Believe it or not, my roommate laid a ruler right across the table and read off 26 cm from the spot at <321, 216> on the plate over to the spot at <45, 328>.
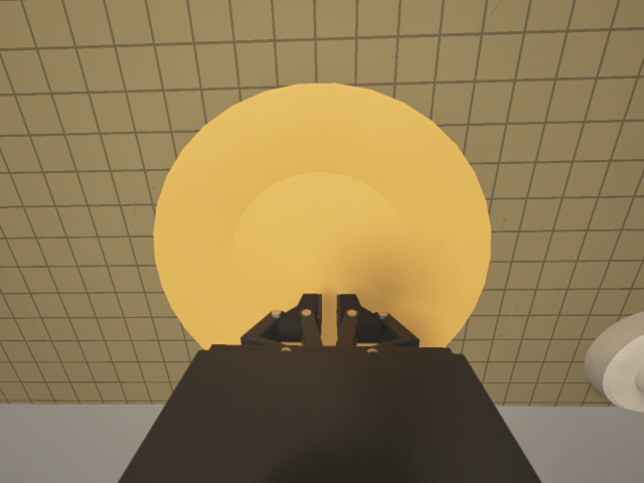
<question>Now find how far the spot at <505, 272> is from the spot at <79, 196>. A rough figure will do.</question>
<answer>32 cm</answer>
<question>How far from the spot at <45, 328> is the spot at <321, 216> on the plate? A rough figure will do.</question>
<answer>26 cm</answer>
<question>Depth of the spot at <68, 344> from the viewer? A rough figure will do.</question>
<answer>24 cm</answer>
